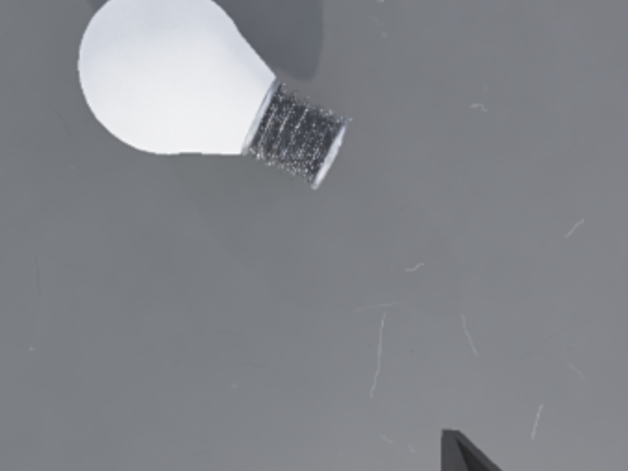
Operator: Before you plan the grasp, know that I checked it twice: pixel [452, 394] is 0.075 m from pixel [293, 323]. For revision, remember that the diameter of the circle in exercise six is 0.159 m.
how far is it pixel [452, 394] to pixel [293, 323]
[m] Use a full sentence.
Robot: From pixel [452, 394] to pixel [293, 323] it is 0.075 m.
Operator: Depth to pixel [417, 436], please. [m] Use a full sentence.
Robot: The range from the camera to pixel [417, 436] is 0.321 m.
